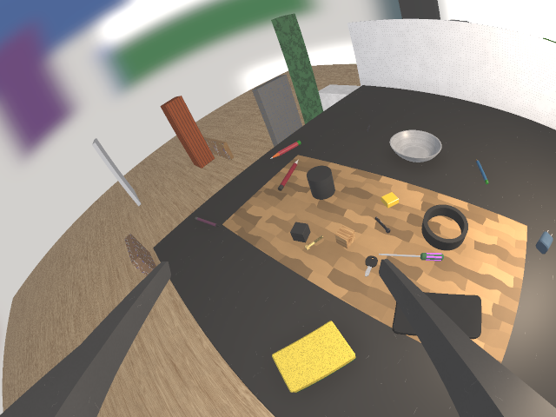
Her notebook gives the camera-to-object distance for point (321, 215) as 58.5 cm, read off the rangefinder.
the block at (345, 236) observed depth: 48 cm
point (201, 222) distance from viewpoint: 72.2 cm
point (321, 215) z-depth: 58.5 cm
